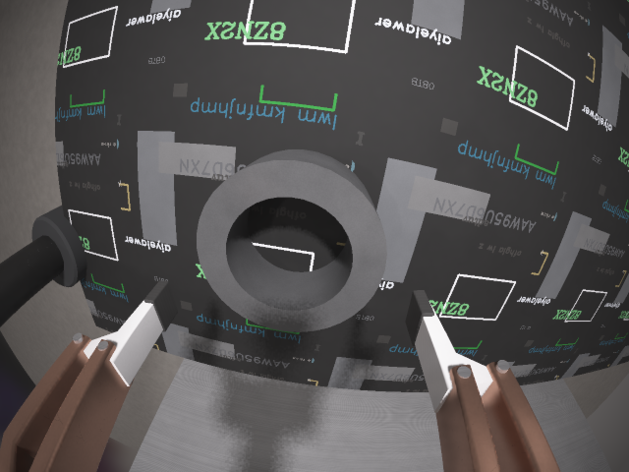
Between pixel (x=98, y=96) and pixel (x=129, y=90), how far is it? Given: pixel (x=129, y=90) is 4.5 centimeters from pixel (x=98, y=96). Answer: 4.5 centimeters
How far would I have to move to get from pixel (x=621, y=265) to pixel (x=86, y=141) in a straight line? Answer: 73 centimeters
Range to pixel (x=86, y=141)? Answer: 22.2 centimeters
